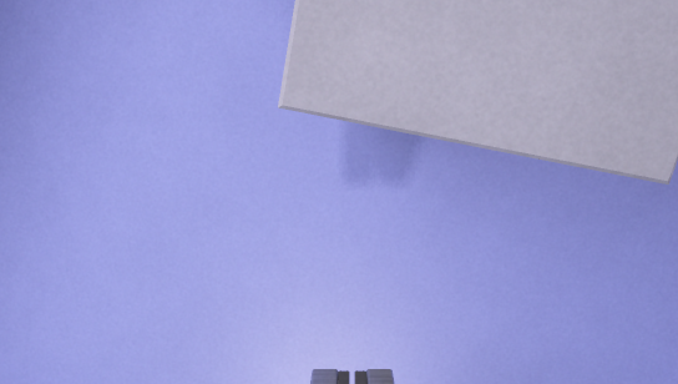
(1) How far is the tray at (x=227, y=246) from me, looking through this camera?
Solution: The tray at (x=227, y=246) sits about 5.6in away.
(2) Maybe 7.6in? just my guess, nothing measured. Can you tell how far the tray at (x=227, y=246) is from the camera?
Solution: 5.6in or so.
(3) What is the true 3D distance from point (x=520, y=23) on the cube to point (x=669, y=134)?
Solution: They're about 0.9in apart.
